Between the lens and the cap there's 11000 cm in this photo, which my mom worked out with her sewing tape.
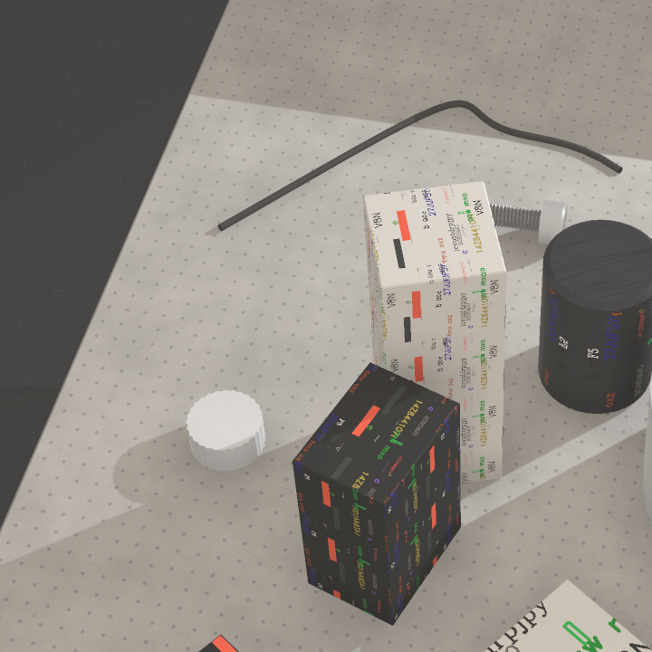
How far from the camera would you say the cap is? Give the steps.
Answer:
11000 cm can't be right, so I'll go by the picture.
Physical span ≈ 4.5 cm
Endpoints: (188, 436), (263, 425)
Span in the image = √((263 − 188)² + (436 − 425)²) = 76 px
Focal length ≈ 1810 px
Distance from the camera = focal length × physical span ÷ span in the image = 1810 × 4.5 ÷ 76 = 107.2 cm
